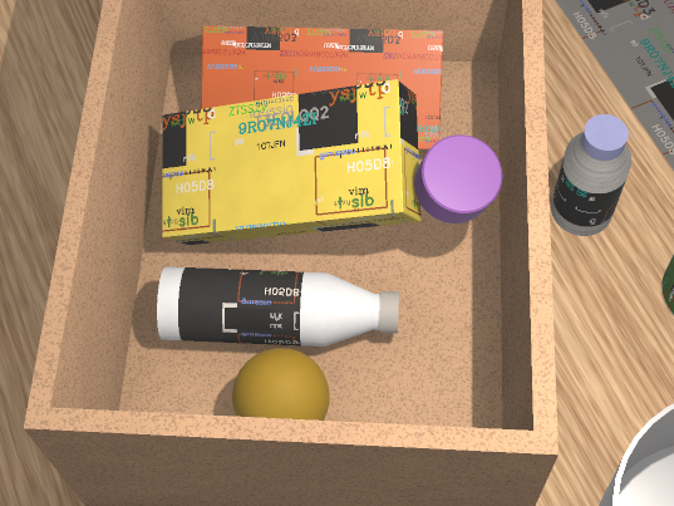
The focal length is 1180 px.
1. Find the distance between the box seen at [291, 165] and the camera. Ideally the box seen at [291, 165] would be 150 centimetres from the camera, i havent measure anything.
83.4 centimetres
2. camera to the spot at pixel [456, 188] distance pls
79.5 centimetres
